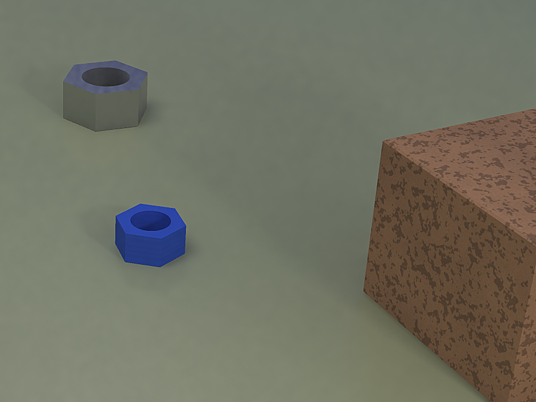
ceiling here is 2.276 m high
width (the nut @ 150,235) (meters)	0.029
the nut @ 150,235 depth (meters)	0.483
